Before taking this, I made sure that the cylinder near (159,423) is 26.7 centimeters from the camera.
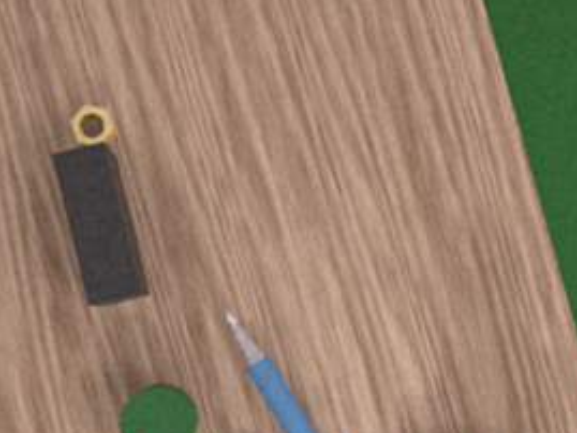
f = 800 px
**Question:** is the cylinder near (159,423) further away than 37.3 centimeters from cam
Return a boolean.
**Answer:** false

